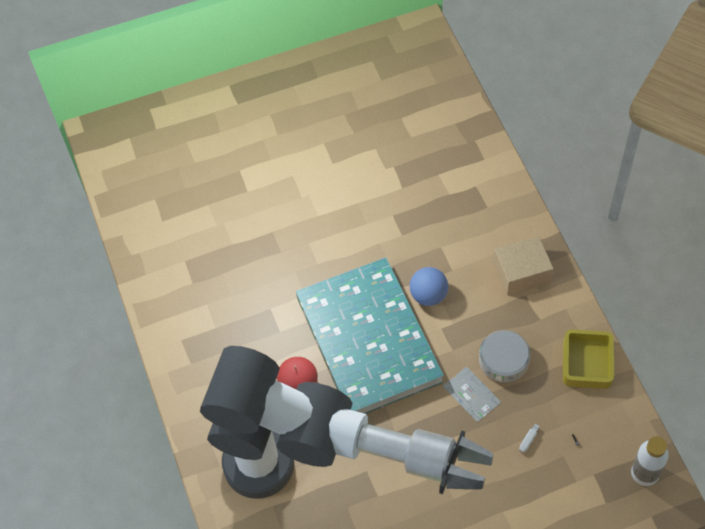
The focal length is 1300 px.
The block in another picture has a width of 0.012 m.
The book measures 0.17 m across.
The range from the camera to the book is 2.18 m.
